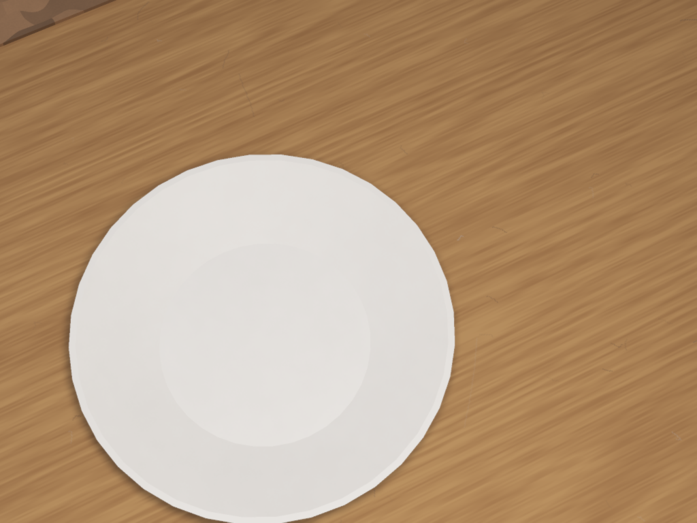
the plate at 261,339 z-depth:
592 mm
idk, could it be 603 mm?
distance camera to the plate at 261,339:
592 mm
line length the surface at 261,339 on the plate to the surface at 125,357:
64 mm
